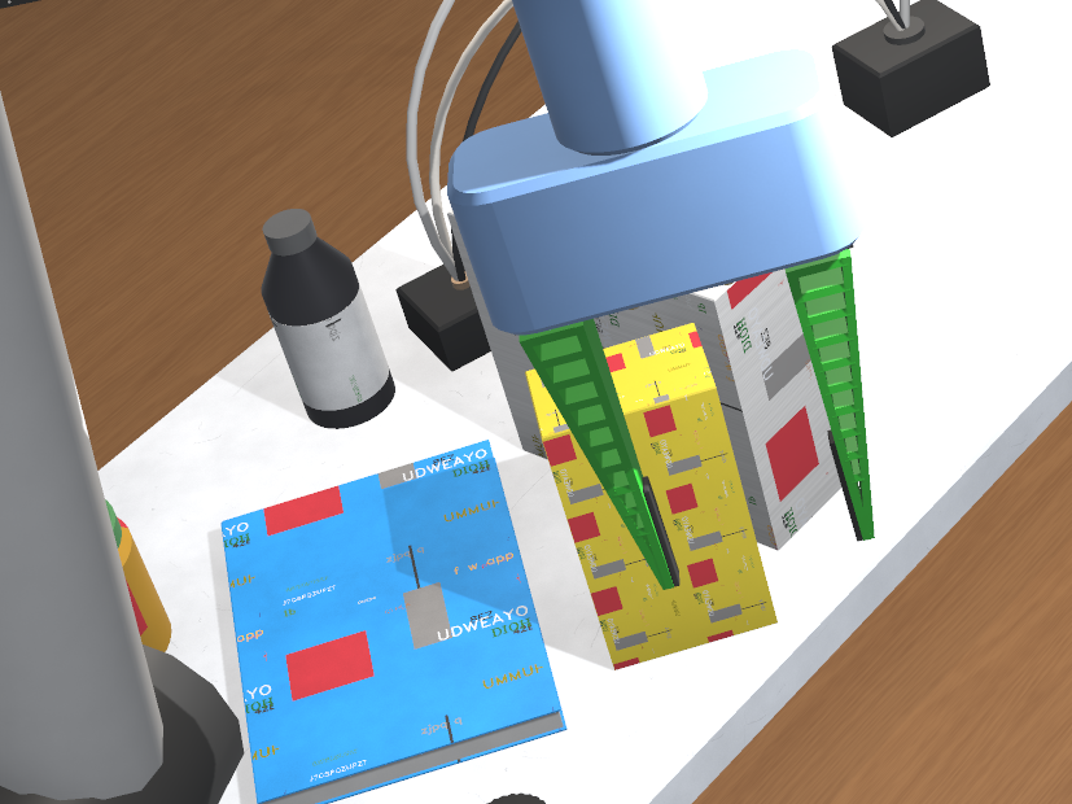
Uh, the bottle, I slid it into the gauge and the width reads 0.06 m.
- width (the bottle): 0.06 m
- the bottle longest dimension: 0.15 m
